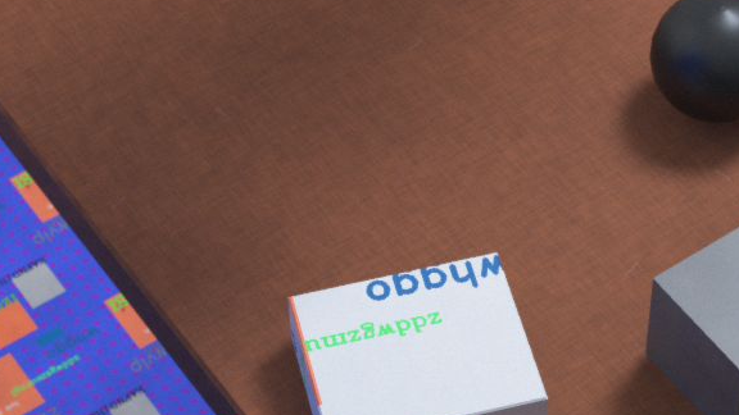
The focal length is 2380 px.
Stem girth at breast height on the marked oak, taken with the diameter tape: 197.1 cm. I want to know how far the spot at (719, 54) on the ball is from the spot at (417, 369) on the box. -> It comes to 19 cm.
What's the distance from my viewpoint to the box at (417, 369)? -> Roughly 91.7 cm.
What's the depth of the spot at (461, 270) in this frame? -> The depth is 94.5 cm.
